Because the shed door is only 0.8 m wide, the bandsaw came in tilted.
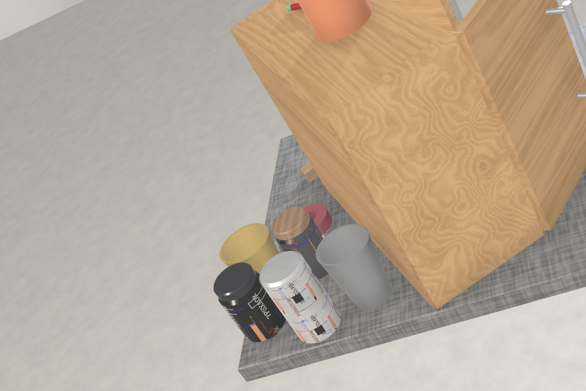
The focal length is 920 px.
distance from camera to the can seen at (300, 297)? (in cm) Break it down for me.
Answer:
Real size: about 13.3 cm
Opposite edges: (273, 257), (327, 338)
Size in the image = sqrt((327 - 273)^2 + (338 - 257)^2) = 97 px
Distance = focal length * real size / size in the image = 920 * 13.3 / 97 = 126.1 cm
